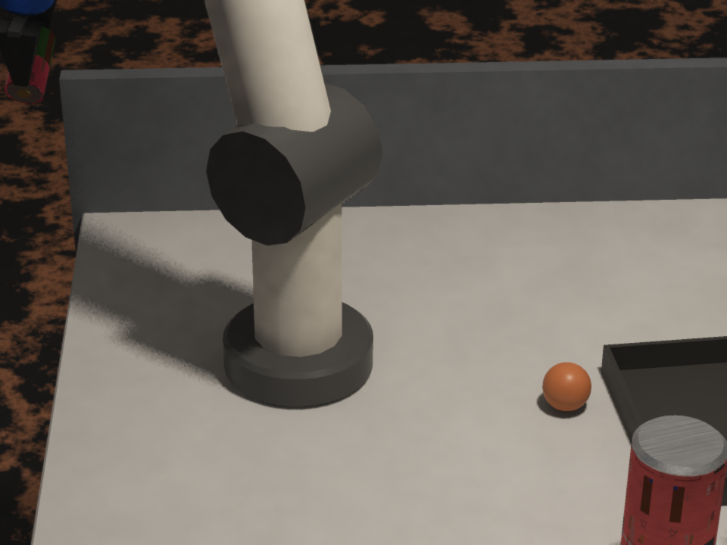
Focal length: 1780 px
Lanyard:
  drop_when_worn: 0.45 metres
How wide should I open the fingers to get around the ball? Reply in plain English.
It measures about 0.04 metres.
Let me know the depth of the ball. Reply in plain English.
About 1.43 metres from the camera.
